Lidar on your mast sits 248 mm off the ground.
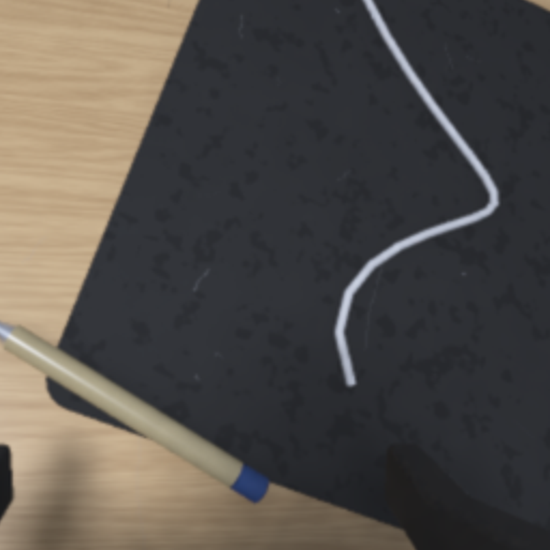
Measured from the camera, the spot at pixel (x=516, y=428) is 291 mm away.
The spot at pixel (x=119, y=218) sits 258 mm from the camera.
